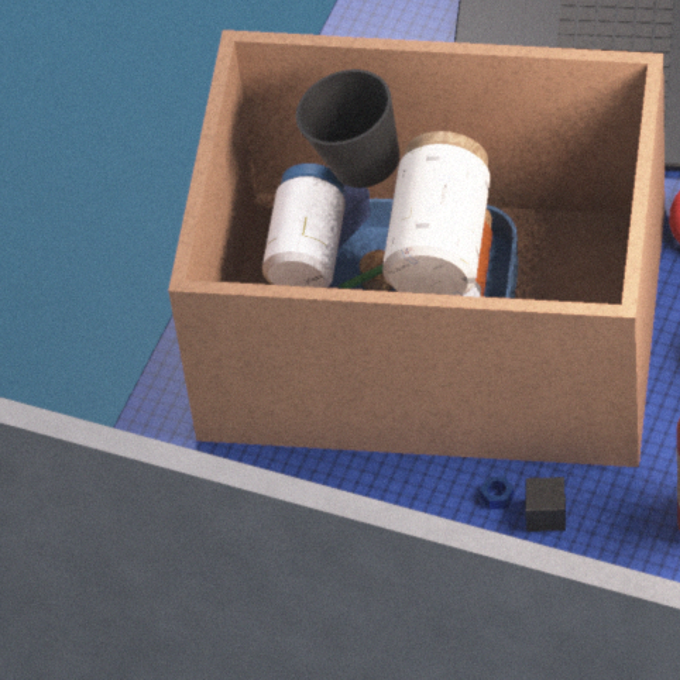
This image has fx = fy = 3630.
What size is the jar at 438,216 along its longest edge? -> Approximately 0.15 m.
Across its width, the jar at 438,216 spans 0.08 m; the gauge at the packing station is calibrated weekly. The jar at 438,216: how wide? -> 0.08 m.
